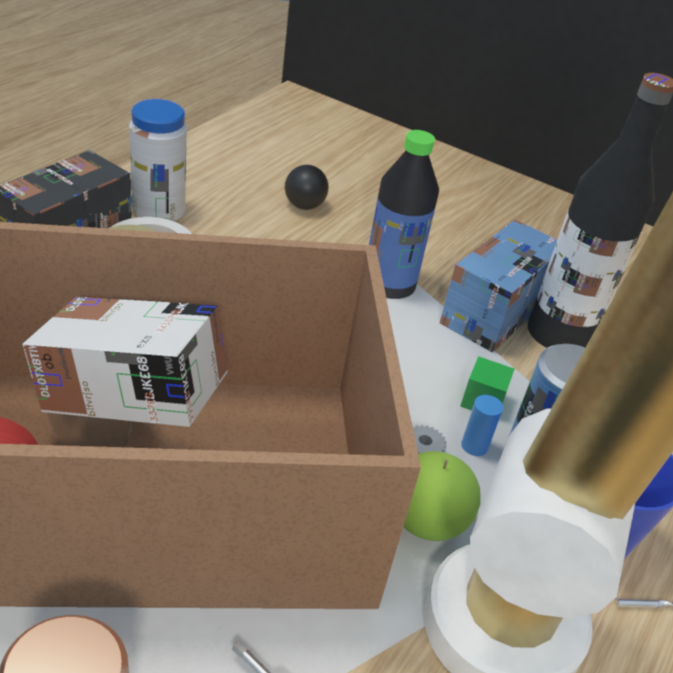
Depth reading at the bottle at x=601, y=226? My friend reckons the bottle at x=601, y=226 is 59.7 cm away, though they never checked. 86.7 cm
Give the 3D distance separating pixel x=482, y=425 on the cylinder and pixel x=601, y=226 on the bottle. 23.8 cm
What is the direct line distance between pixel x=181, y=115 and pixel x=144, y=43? 217.1 cm
